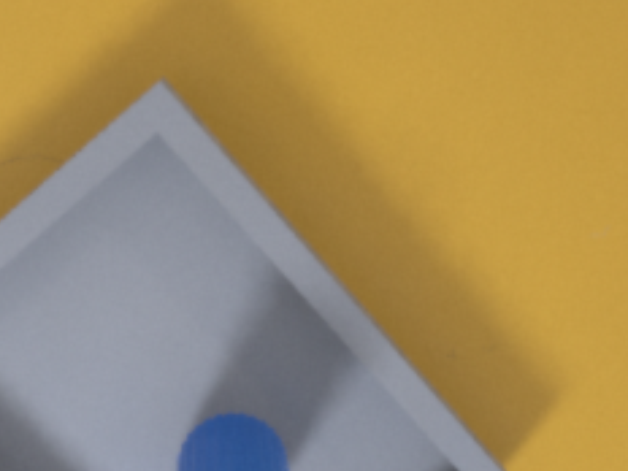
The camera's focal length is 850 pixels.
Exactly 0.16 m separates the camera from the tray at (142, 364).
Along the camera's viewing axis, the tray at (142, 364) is 0.16 m out.
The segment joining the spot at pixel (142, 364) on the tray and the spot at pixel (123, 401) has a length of 0.009 m.
